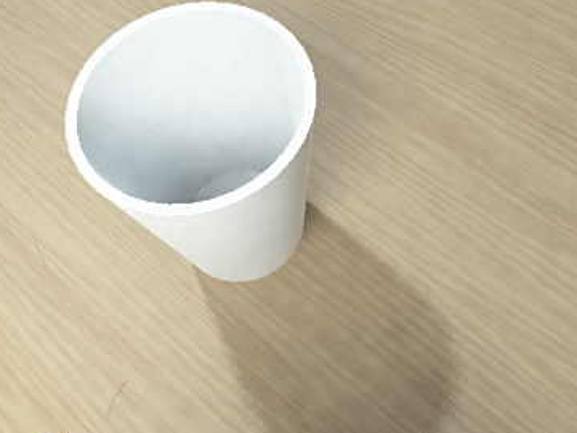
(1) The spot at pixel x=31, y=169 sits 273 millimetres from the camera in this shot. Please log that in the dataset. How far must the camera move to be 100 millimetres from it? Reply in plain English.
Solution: It works out to 173 millimetres.
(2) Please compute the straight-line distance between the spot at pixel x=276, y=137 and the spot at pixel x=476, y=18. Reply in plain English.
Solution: I get 122 millimetres.
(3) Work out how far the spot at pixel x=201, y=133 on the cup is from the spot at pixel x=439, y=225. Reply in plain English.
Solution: I get 98 millimetres.
